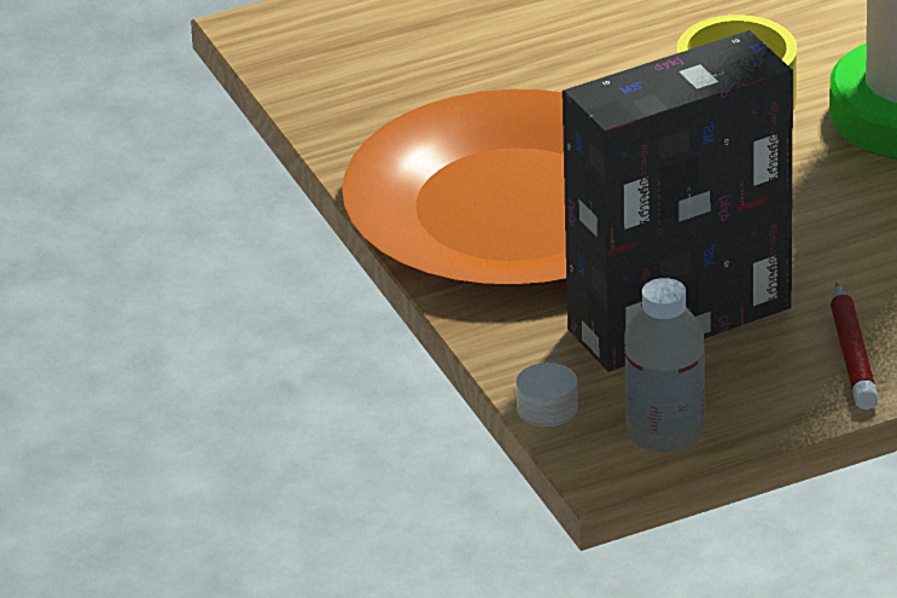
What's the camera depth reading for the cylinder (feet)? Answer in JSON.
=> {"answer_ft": 12}
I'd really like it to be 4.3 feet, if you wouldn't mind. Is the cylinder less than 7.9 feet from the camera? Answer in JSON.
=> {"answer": false}
